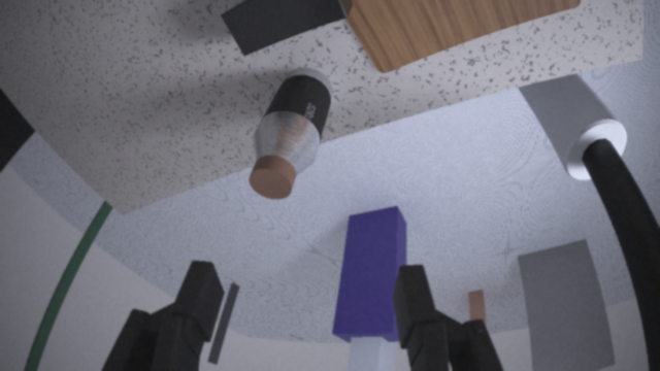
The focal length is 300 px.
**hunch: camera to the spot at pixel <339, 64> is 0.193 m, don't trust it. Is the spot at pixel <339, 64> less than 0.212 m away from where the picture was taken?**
no

